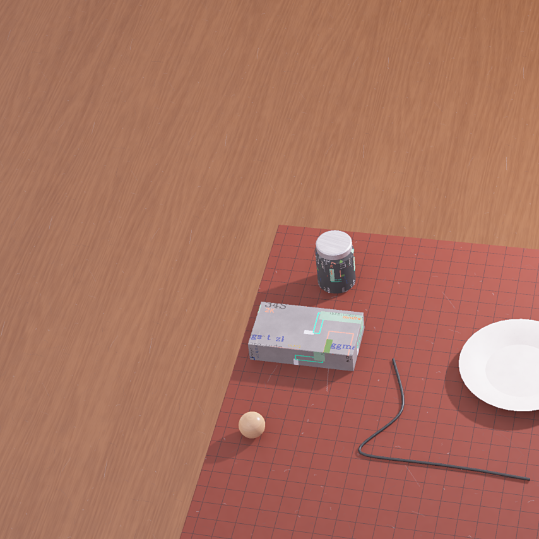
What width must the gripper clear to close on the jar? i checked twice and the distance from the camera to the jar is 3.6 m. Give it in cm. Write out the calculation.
Distance from the camera: about 360.0 cm (from the question)
Endpoints: (316, 263), (354, 260)
Apparent span = sqrt((354 - 316)^2 + (263 - 260)^2) = 38 px
Focal length: about 1670 px
Real span = distance from the camera * apparent span / focal length = 360.0 * 38 / 1670 = 8.2 cm
